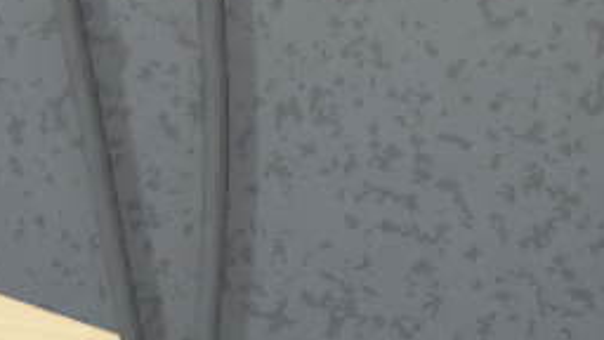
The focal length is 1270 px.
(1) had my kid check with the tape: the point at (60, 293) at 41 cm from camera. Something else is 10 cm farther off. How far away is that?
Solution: Going by the figure you gave, it's 51 cm.
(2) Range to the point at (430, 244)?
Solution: It's 39.9 cm away.
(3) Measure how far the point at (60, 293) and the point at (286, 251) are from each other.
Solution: I get 7.5 cm.
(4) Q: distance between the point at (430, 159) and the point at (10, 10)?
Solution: I get 13.5 cm.
